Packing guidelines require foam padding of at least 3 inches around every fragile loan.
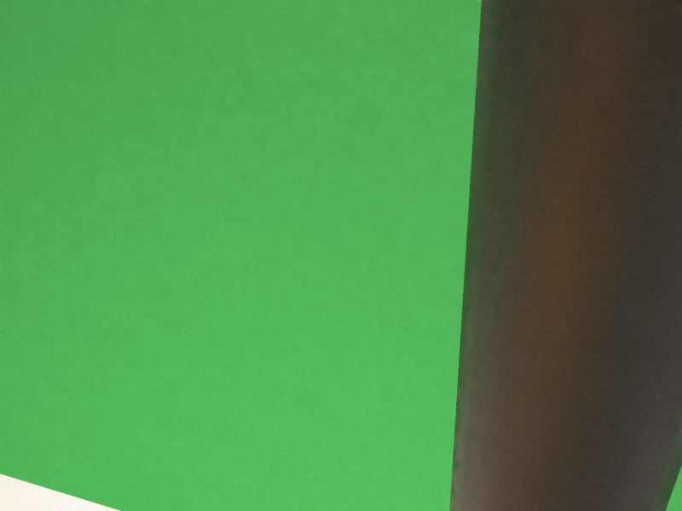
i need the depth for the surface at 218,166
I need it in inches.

The depth is 85.8 inches.

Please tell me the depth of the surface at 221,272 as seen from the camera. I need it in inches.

Maybe 74.5 inches.

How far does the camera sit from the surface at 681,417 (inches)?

Estimated at 9.4 inches.

